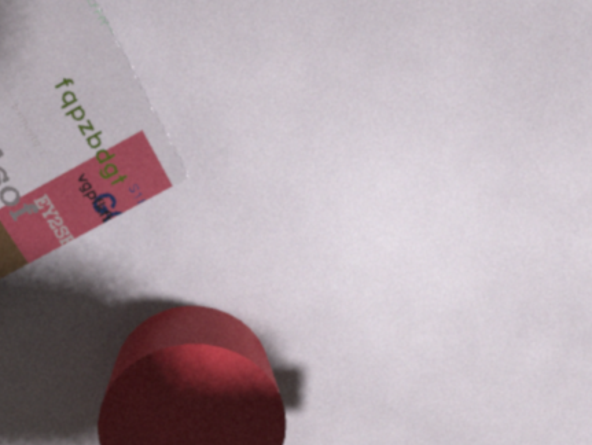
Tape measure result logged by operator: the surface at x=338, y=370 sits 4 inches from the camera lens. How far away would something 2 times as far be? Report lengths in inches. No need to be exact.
8 inches

